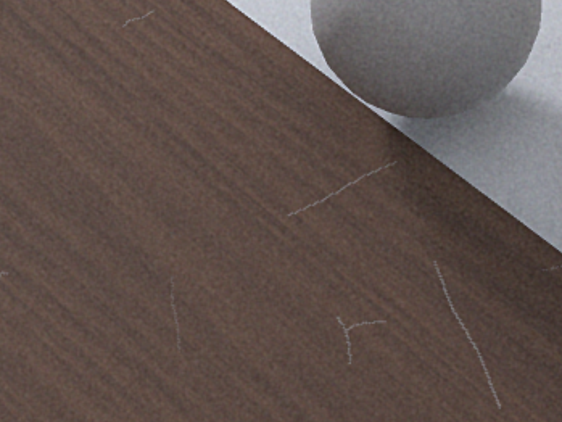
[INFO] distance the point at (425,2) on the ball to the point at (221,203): 5cm
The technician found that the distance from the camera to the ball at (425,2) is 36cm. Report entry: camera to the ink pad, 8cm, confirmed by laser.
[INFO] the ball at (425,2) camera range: 36cm
